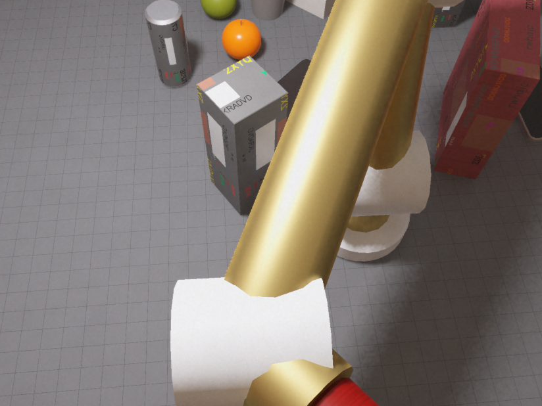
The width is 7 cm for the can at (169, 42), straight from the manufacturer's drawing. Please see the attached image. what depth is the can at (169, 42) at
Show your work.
True size ≈ 7.0 cm (given)
Edges: (152, 46), (186, 39)
Size in the image = √((186 − 152)² + (46 − 39)²) = 35 px
Focal length ≈ 530 px
Distance from the camera = focal length × true size / size in the image = 530 × 7.0 / 35 = 106.0 cm
